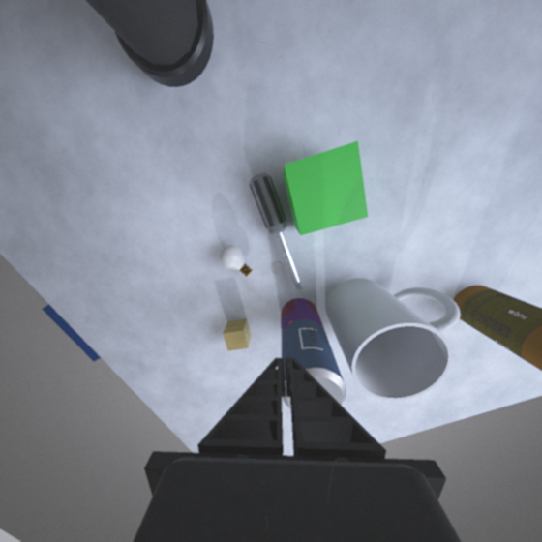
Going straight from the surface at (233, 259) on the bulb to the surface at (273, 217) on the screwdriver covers 0.068 meters.
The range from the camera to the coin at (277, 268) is 0.265 meters.
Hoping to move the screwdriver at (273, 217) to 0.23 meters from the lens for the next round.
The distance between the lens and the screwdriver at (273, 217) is 0.223 meters.
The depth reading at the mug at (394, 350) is 0.235 meters.
